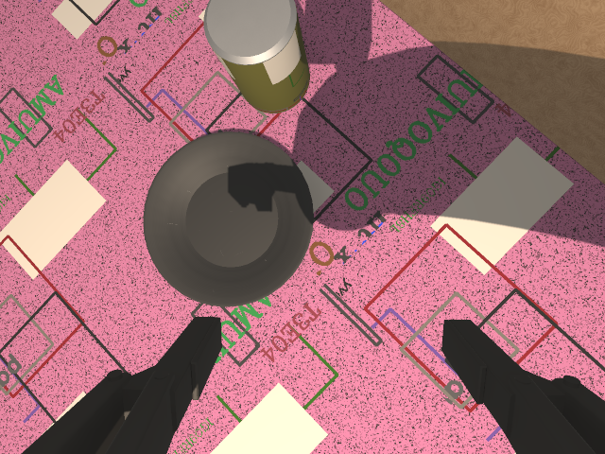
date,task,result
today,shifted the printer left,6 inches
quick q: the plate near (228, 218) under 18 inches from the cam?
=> Yes.
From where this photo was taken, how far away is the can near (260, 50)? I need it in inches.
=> 11.2 inches.
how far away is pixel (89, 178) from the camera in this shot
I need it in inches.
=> 16.3 inches.
